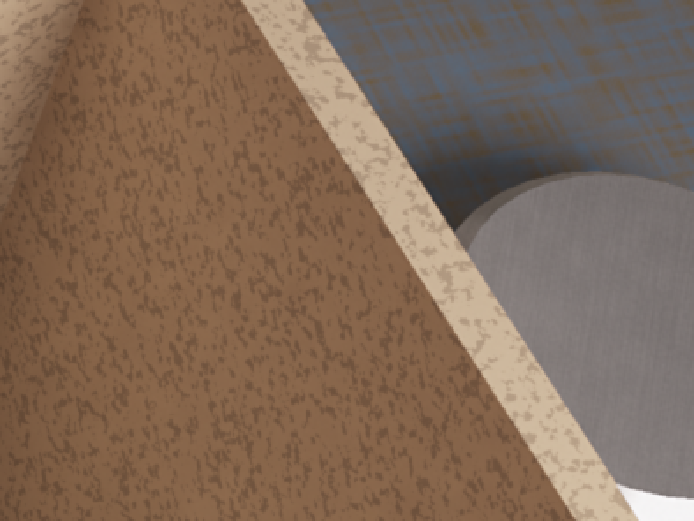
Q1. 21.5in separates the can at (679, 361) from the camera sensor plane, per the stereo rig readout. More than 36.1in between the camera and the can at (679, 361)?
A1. no

